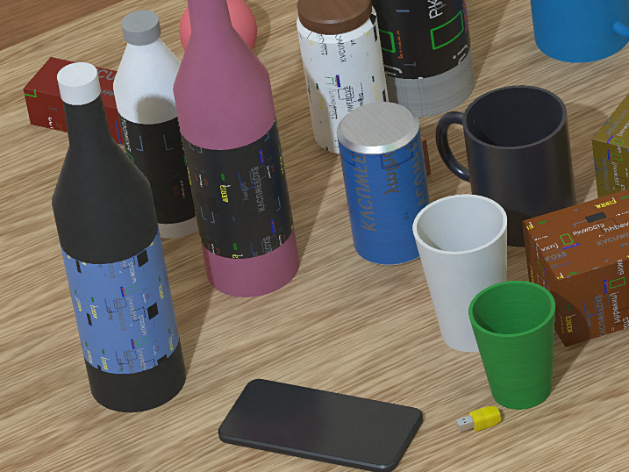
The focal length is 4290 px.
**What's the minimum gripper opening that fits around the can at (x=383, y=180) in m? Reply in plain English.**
The physical width of the can at (x=383, y=180) comes out to 0.06 meters.

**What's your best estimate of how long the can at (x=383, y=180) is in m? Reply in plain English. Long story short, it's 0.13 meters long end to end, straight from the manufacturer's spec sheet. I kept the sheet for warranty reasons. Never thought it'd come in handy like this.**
Along its longest axis, the can at (x=383, y=180) measures 0.13 meters.

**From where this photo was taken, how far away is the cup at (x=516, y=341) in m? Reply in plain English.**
The range from the camera to the cup at (x=516, y=341) is 3.17 meters.

